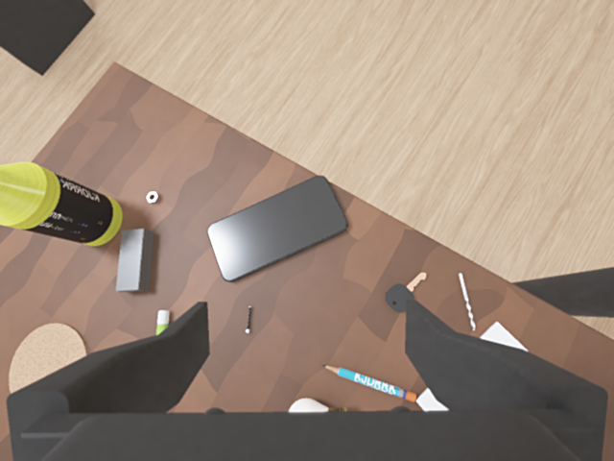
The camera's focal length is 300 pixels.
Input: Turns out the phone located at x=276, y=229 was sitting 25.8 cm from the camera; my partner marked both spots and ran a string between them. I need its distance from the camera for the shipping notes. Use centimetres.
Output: 25.8 cm
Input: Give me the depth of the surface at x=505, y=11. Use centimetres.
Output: 100.6 cm
